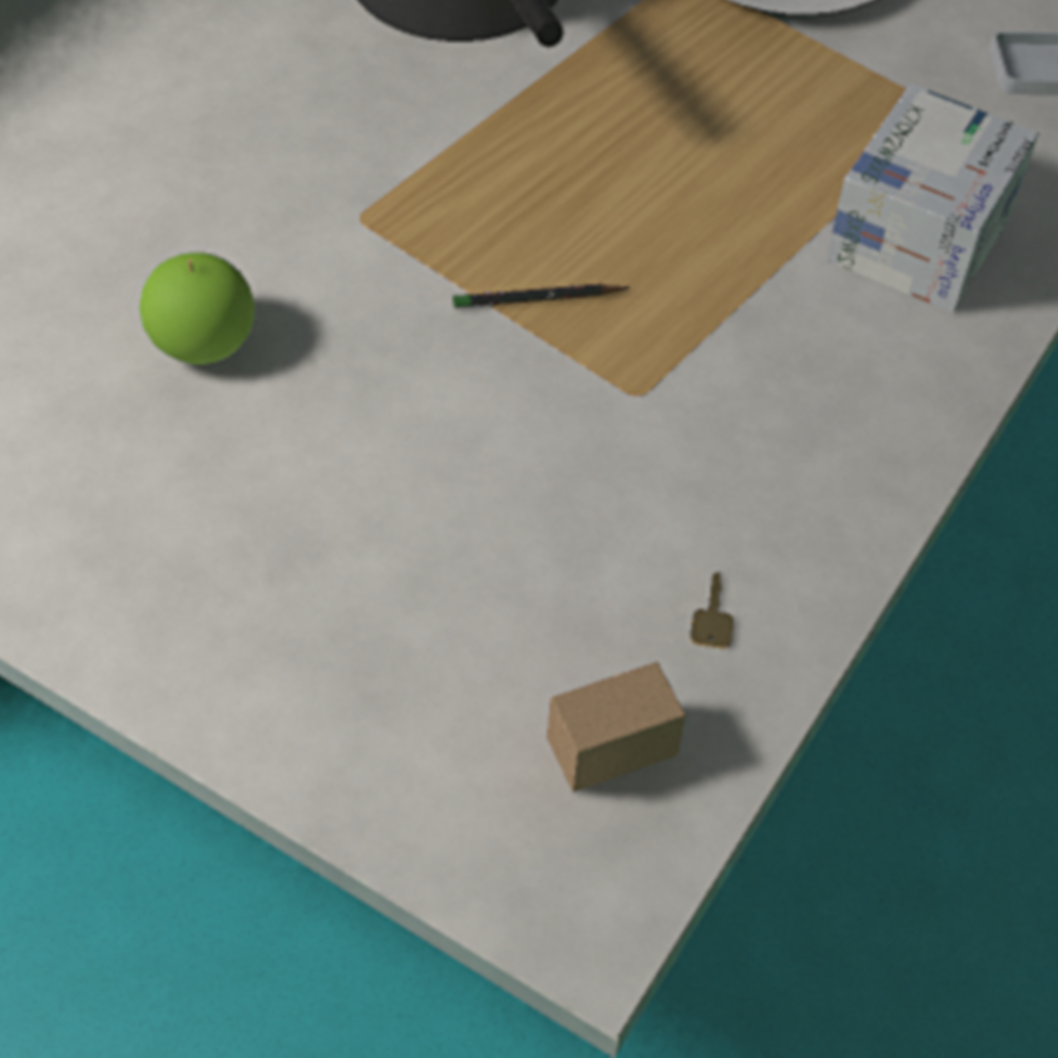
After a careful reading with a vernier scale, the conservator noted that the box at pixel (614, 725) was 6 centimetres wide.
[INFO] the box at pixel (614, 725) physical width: 6 centimetres
